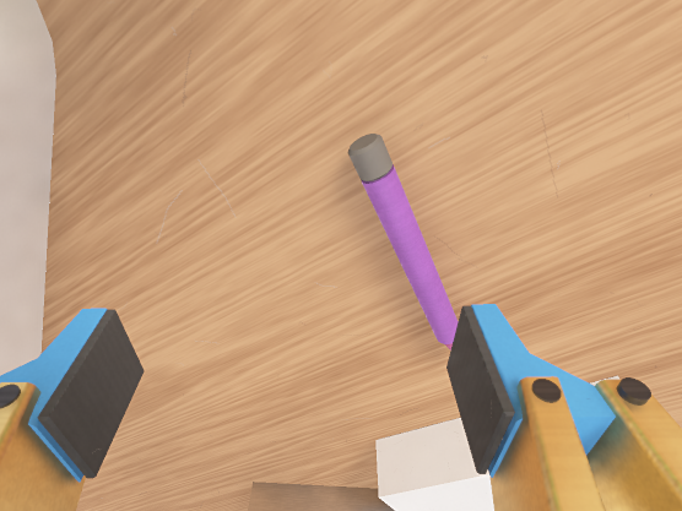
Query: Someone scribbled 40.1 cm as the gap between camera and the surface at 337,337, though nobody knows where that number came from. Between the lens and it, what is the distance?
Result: The z-distance from the camera to the surface at 337,337 is 17.4 cm.
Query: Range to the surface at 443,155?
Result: Seen from the camera, the surface at 443,155 lies at a depth of 12.2 cm.
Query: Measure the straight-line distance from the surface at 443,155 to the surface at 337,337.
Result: Straight-line distance, the surface at 443,155 to the surface at 337,337: 9.1 cm.
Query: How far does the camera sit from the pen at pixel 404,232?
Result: Relative to the camera, the pen at pixel 404,232 sits at a depth of 12.7 cm.
